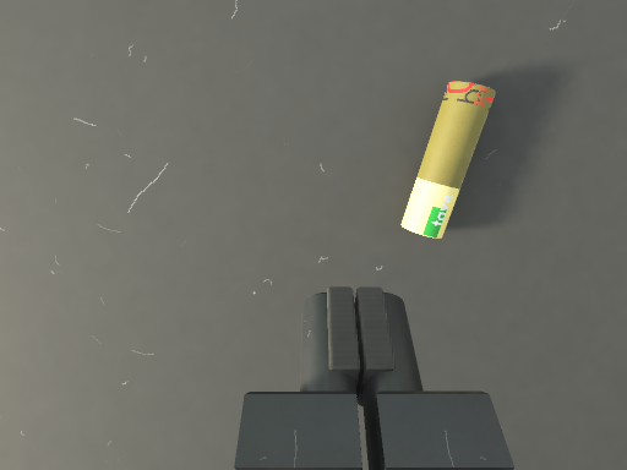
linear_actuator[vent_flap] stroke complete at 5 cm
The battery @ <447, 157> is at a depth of 15.9 cm.
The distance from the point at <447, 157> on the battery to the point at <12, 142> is 26.9 cm.
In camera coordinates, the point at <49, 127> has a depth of 22.3 cm.
